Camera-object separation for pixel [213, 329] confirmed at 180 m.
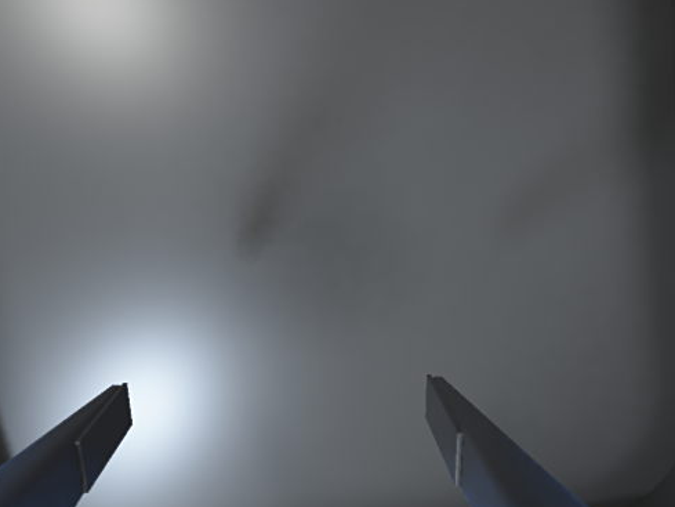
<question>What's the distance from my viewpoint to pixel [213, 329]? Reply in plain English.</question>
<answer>I think there's been a mix-up: it looks like 182 millimetres, not 180 m.</answer>
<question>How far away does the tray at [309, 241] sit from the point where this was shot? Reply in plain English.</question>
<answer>About 179 millimetres.</answer>
